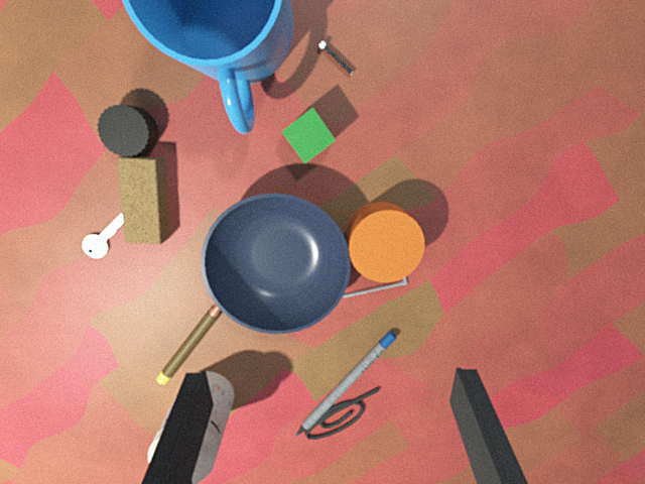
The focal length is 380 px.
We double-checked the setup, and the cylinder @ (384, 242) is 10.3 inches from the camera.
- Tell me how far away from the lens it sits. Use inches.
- 10.3 inches, as you mentioned.
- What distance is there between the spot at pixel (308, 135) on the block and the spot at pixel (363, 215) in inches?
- It comes to 2.6 inches.
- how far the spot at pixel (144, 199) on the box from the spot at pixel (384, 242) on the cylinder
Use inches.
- It comes to 6.5 inches.
